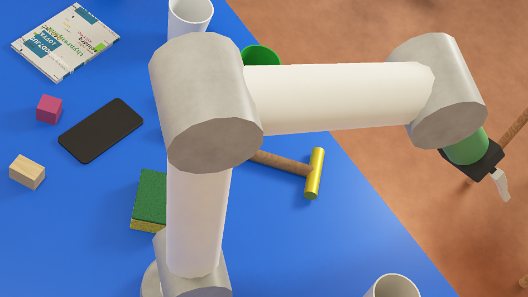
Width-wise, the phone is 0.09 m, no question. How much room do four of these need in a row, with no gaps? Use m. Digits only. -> 0.36
